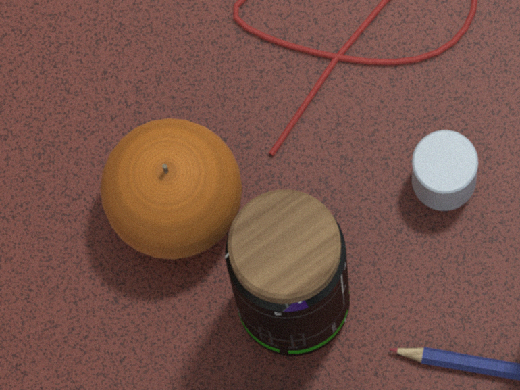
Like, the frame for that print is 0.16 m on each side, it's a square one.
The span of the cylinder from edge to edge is 0.03 m.
